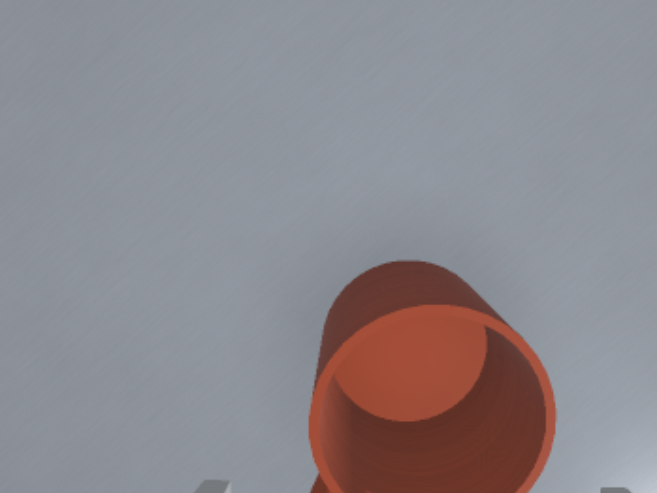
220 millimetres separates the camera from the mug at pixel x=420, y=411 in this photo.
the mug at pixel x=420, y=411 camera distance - 220 millimetres
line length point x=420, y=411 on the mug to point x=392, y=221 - 73 millimetres
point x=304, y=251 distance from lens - 217 millimetres
